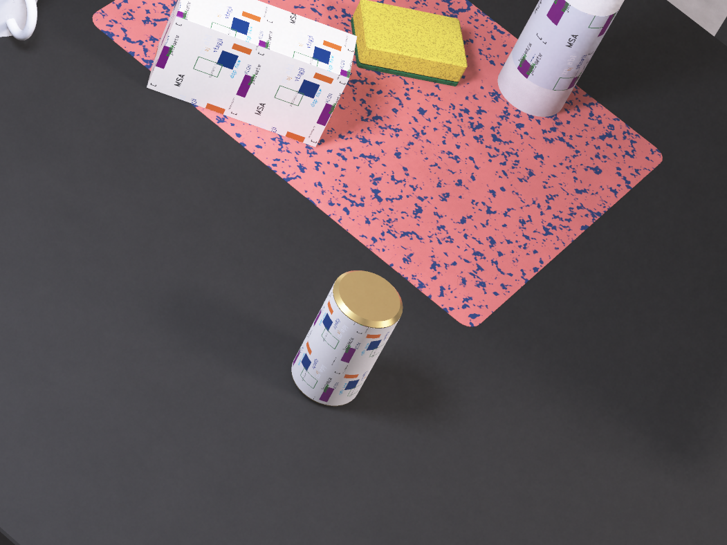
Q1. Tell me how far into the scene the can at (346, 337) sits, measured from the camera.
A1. 2.33 metres

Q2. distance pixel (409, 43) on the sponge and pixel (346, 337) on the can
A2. 0.5 metres

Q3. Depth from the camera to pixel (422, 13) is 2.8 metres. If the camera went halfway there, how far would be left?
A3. 1.4 metres

